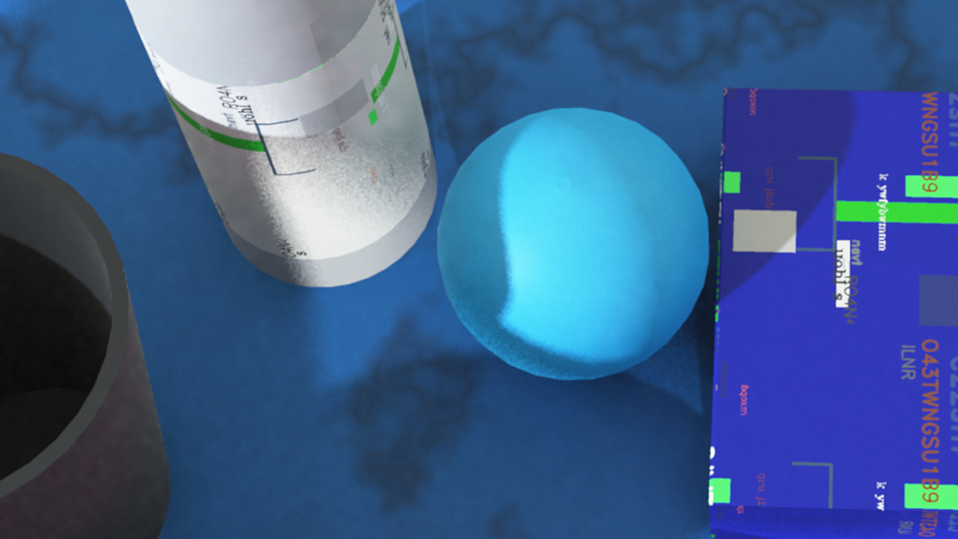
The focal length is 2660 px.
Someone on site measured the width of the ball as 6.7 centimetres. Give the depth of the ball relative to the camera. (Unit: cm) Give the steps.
Real span ~ 6.7 cm (from the question)
Opposite edges: (442, 276), (705, 210)
Span in pixels = sqrt((705 - 442)**2 + (276 - 210)**2) = 271 px
Distance = focal length * real span / span in pixels = 2660 * 6.7 / 271 = 65.8 cm
